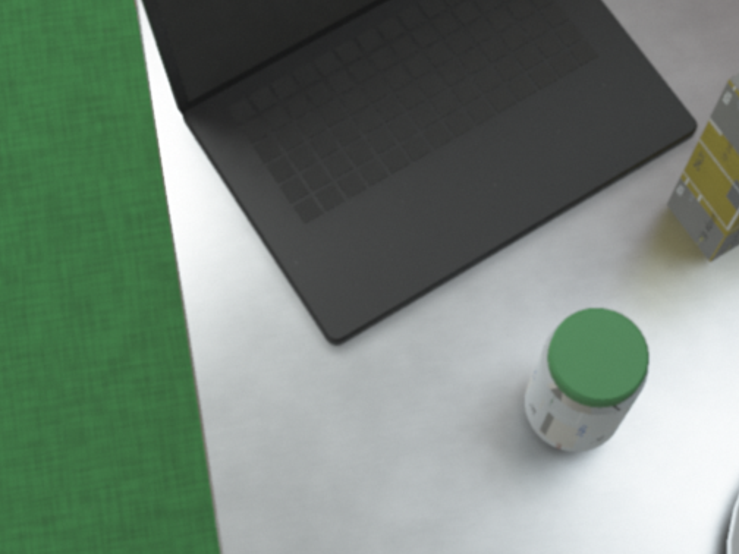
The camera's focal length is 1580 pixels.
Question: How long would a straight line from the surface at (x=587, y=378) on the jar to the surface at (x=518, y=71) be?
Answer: 11.7 in

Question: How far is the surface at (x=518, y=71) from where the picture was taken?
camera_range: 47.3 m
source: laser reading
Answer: It looks closer to 47.3 in, so I'd double-check that 47.3 m.

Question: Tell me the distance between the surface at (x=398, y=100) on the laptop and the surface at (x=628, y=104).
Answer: 6.8 in

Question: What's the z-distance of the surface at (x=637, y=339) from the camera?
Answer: 39.9 in

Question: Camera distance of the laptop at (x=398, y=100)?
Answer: 46.9 in

